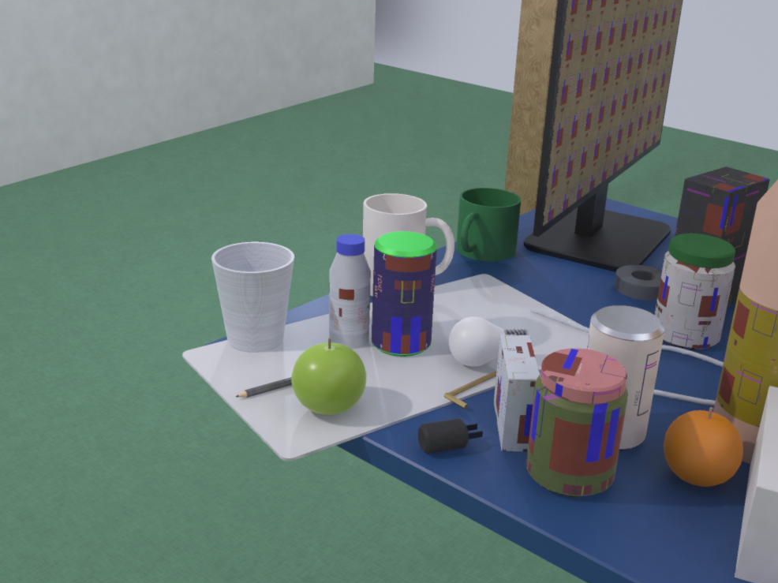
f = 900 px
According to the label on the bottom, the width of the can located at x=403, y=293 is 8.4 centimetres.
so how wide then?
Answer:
8.4 centimetres
